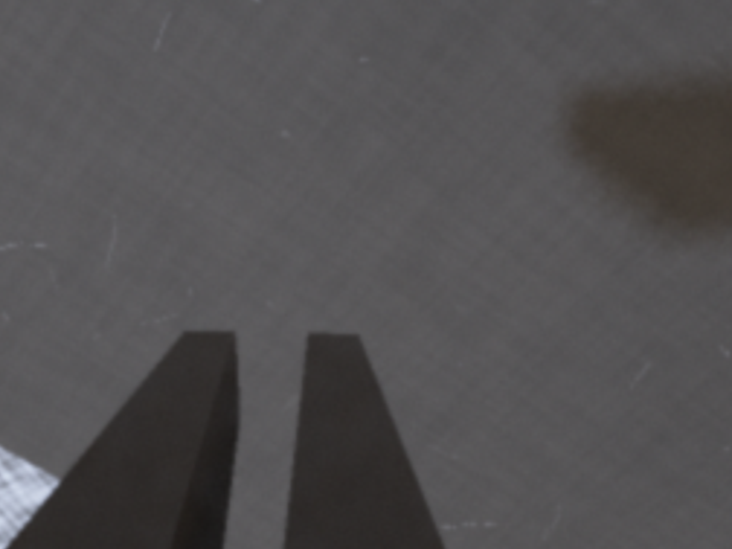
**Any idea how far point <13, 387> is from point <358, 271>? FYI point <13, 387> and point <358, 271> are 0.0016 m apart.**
That 0.0016 m doesn't fit this picture. I'd estimate 0.132 m.

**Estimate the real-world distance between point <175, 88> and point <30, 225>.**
around 0.068 m

